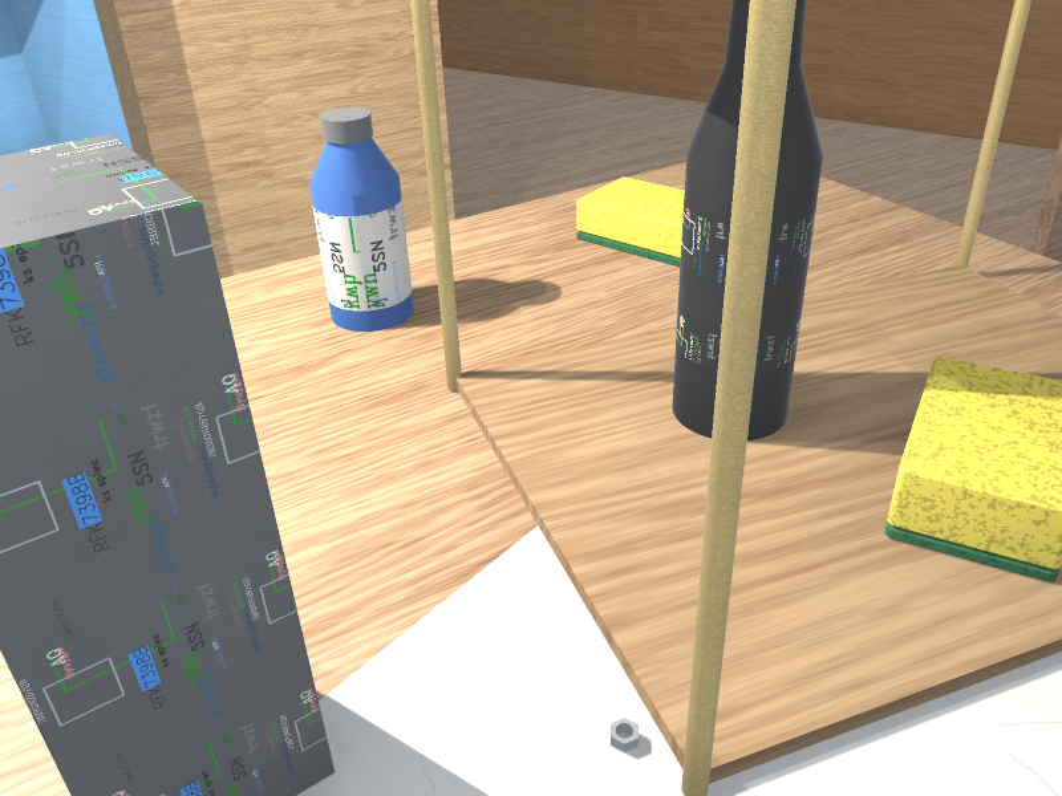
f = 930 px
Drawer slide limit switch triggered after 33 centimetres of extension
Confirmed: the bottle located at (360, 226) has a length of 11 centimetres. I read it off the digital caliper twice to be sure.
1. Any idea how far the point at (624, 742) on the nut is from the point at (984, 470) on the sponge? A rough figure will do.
approximately 15 centimetres
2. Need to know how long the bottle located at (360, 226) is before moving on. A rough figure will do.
11 centimetres
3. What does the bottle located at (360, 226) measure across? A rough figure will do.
approximately 4 centimetres
